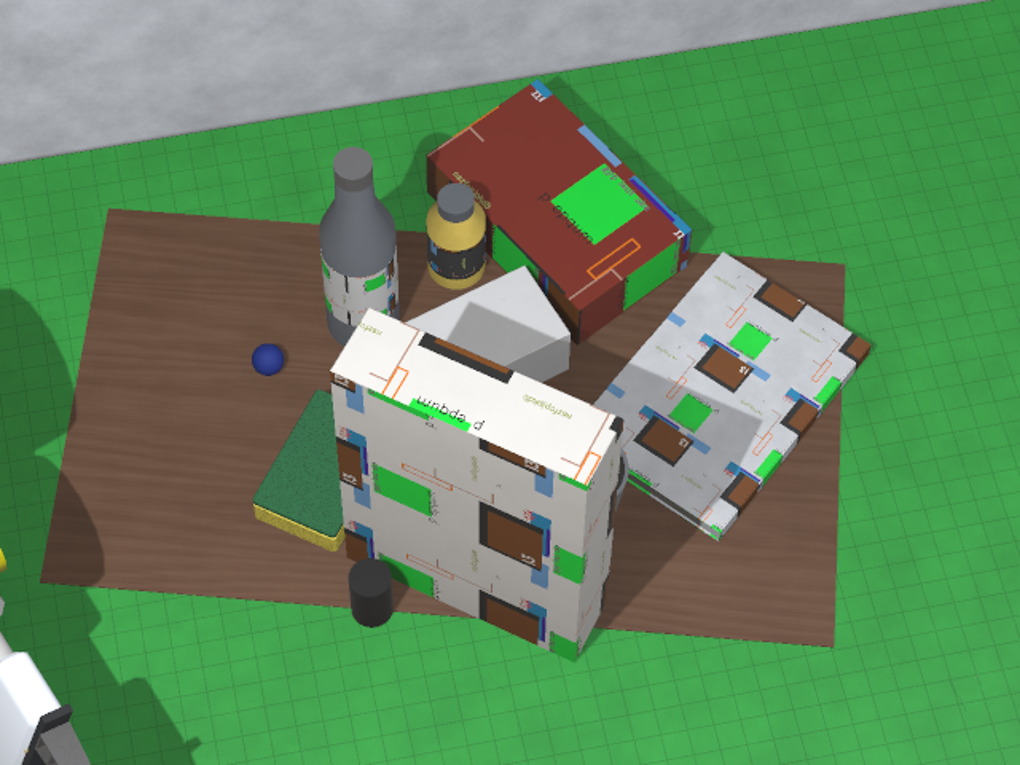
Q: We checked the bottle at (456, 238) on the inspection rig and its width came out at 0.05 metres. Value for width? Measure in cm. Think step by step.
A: True size: about 5.0 cm (from the question)
There's nothing to calculate: the width is 5.0 cm.
